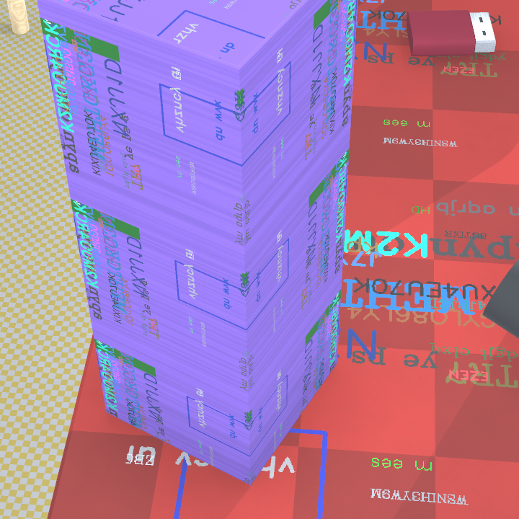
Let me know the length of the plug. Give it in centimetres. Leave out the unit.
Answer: 4.8
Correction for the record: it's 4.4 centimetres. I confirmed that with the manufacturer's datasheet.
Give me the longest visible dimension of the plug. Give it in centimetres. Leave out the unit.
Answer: 4.4
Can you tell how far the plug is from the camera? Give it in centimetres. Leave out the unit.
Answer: 61.4
